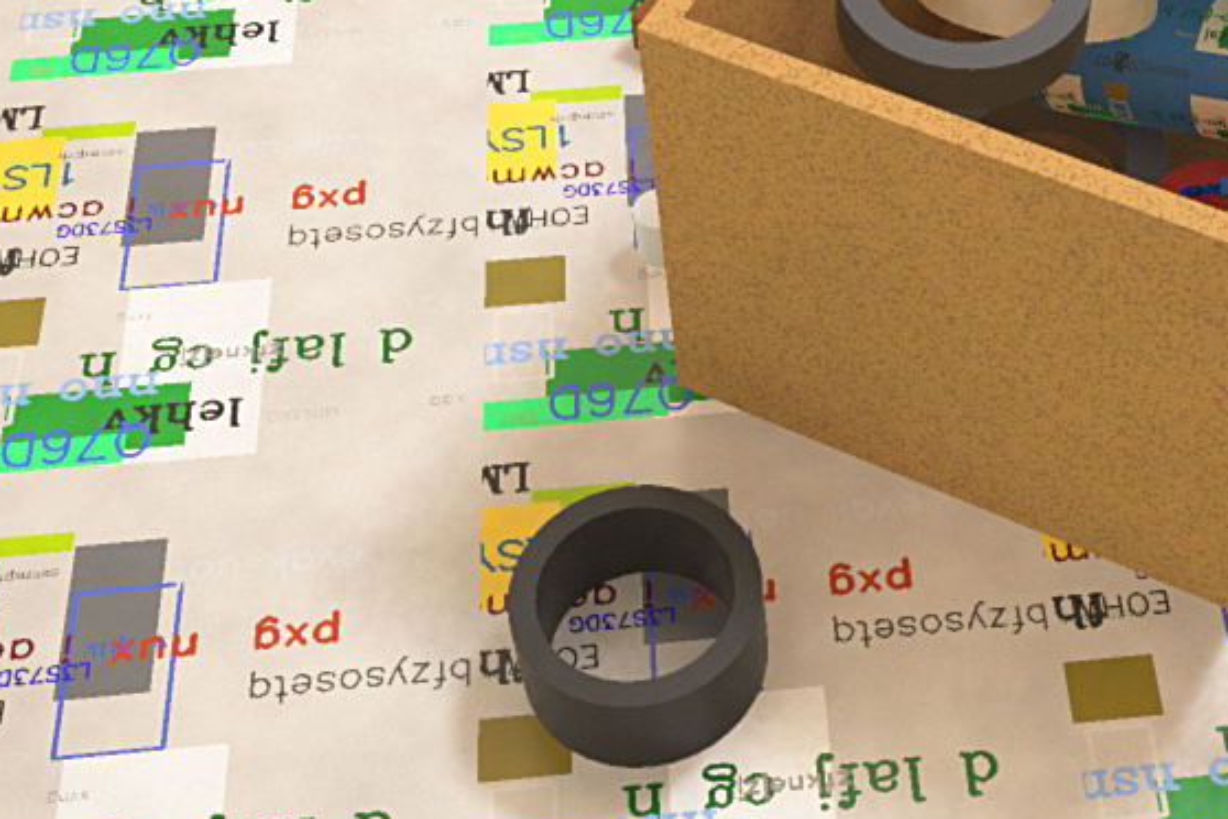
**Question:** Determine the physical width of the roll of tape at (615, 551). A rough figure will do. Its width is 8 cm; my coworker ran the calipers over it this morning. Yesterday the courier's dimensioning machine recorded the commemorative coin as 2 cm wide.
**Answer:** 8 cm

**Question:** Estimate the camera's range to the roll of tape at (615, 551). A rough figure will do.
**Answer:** 80 cm

